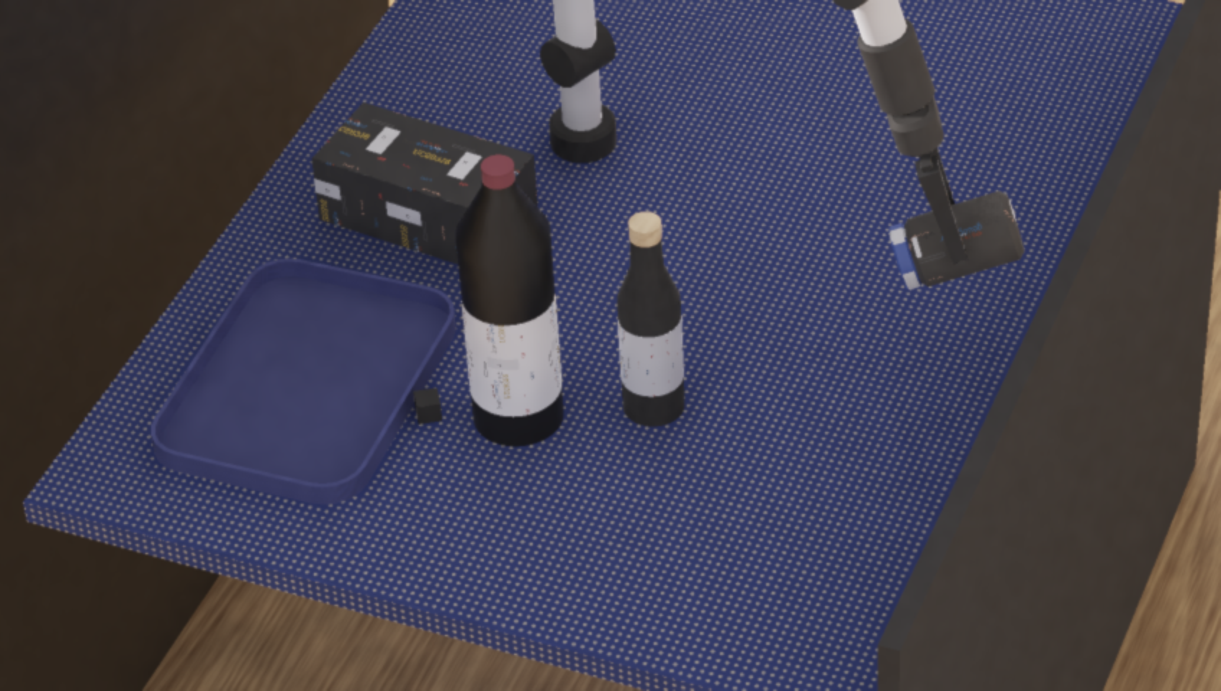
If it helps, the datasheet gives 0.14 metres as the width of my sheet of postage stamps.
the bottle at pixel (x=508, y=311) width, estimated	0.09 metres.
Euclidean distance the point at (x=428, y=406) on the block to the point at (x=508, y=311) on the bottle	0.18 metres.
